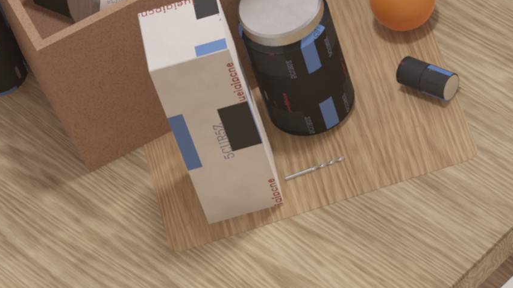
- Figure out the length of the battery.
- 0.06m
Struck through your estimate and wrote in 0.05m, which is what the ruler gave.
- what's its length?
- 0.05m
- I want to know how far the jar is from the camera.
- 2.05m
